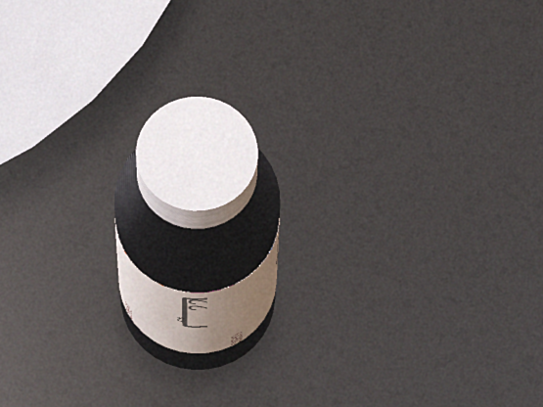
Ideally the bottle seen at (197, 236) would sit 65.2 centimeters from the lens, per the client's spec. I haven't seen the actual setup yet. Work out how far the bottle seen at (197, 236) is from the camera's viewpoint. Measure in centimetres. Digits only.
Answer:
94.5
